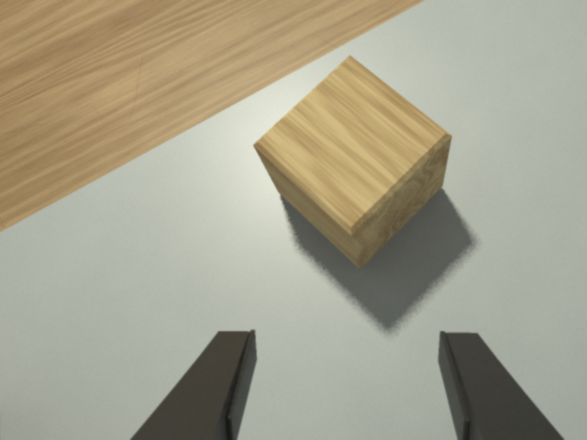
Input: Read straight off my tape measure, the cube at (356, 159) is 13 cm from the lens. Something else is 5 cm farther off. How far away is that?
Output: 18 cm
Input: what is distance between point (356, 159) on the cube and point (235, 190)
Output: 5 cm
